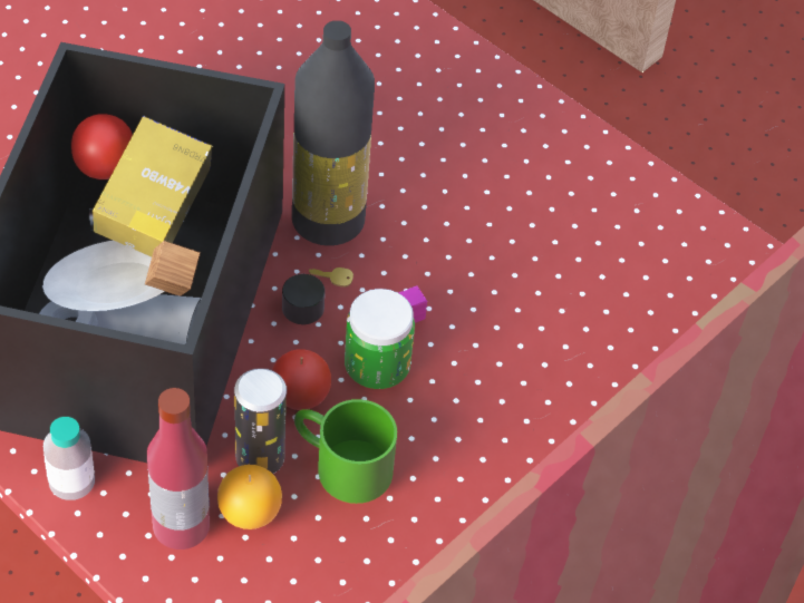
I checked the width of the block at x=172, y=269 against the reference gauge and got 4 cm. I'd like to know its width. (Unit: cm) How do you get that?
Physical size = 4.0 cm (as stated)
So the width is 4.0 cm.
